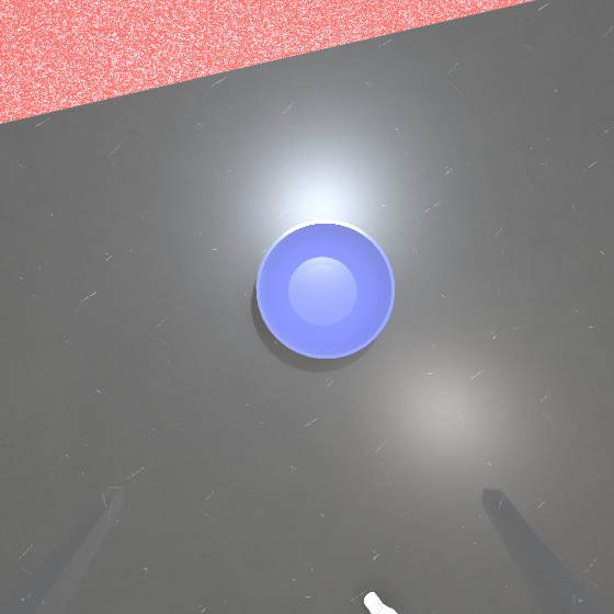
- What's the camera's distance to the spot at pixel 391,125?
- 45.3 cm
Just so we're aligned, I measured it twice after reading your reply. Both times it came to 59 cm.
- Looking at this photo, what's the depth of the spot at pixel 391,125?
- 59 cm
